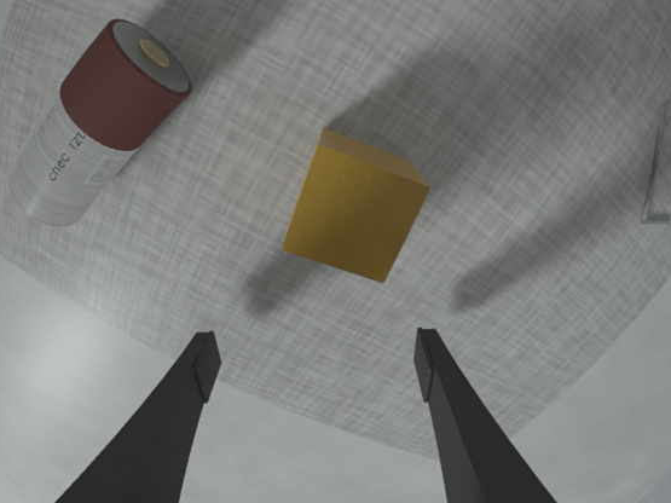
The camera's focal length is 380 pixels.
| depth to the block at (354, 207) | 9.5 centimeters |
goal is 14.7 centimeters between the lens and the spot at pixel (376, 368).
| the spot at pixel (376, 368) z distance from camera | 15.8 centimeters |
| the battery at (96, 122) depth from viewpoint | 8.1 centimeters |
